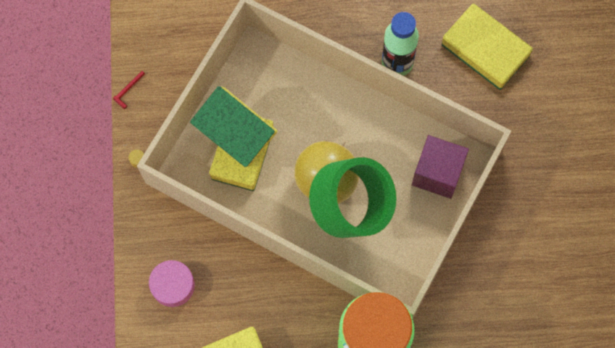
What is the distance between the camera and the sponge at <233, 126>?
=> Roughly 1.45 metres.
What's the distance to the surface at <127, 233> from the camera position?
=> Roughly 1.49 metres.
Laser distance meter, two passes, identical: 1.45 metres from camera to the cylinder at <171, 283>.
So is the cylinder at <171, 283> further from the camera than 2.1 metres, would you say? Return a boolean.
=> False
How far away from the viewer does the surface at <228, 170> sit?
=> Roughly 1.48 metres.
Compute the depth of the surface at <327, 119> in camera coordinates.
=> Roughly 1.53 metres.
